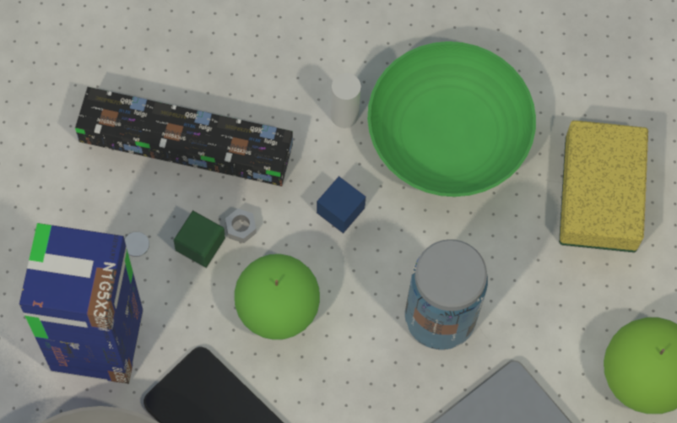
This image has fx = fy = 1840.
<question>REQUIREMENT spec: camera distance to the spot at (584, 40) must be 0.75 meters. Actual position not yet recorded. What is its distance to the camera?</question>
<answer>1.75 meters.</answer>
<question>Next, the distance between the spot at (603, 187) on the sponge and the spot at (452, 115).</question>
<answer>0.16 meters.</answer>
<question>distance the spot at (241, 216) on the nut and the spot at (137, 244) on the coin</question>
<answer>0.1 meters.</answer>
